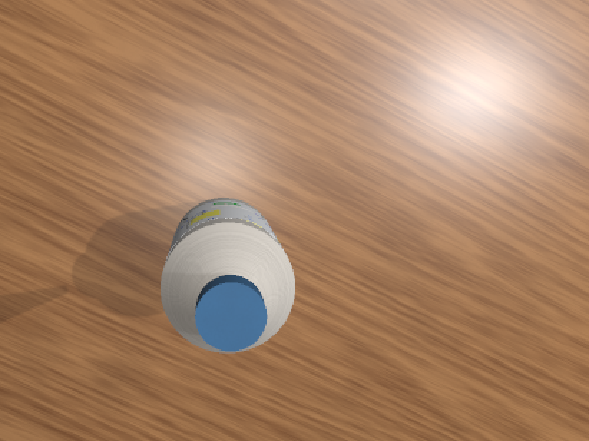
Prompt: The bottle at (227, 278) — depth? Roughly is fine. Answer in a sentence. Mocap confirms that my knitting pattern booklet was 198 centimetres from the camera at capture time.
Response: The camera sees the bottle at (227, 278) at a depth of 25 centimetres.

